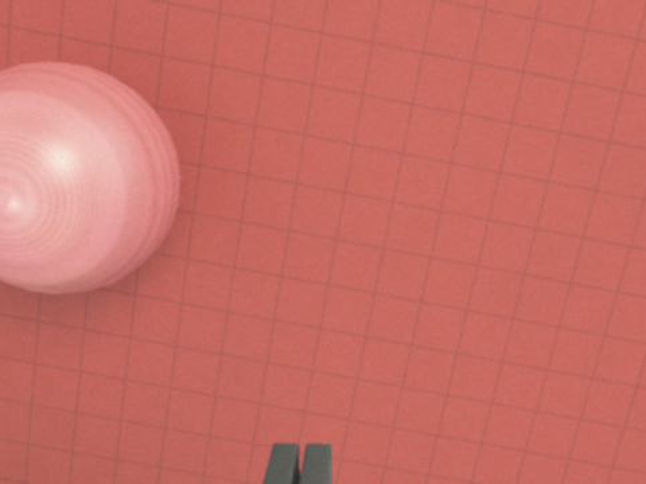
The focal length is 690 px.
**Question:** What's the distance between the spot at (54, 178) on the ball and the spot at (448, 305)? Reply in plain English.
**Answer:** My estimate is 138 mm.

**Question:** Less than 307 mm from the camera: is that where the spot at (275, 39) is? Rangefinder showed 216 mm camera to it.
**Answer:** yes

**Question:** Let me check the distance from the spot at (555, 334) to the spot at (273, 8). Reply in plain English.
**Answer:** 141 mm

